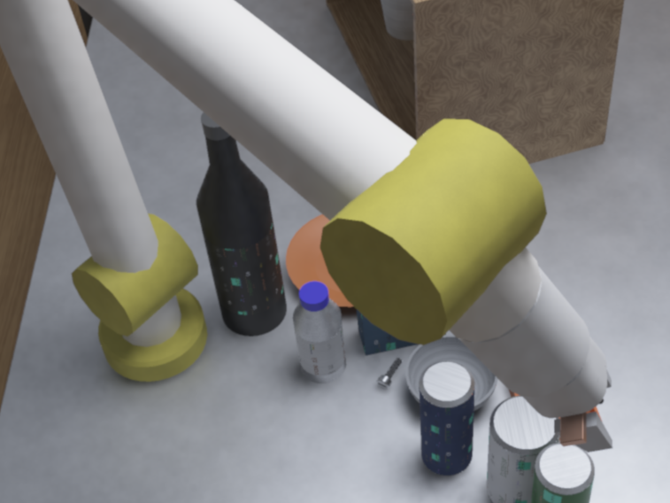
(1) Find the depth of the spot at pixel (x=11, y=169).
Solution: Approx. 2.9 m
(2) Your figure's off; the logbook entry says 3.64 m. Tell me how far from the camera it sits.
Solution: 3.64 m
